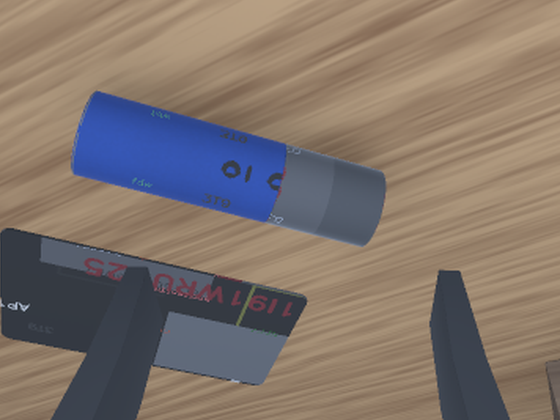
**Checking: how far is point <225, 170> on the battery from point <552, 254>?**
~94 mm.

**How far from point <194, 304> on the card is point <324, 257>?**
~44 mm.

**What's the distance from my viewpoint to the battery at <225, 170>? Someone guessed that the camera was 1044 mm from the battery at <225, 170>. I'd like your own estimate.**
~127 mm.

